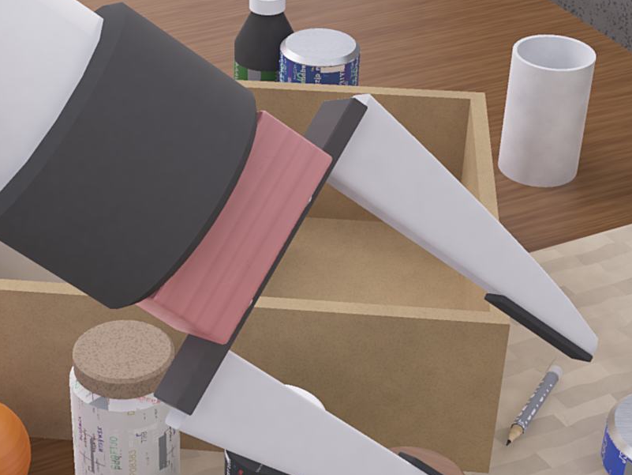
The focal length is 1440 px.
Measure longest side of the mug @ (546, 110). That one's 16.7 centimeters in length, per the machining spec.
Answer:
16.7 centimeters
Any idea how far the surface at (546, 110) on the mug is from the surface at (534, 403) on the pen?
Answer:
About 40.4 centimeters
